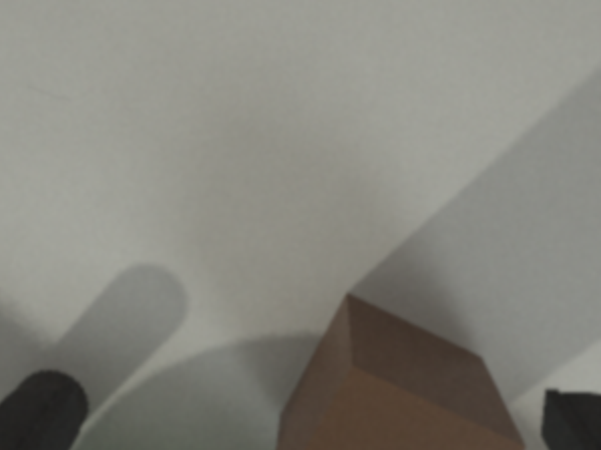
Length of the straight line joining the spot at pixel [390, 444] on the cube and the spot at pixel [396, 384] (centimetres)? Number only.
1.6
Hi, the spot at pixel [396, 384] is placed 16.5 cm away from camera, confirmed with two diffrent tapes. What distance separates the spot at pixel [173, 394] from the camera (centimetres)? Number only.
22.2
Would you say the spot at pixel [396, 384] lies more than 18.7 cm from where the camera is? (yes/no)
no
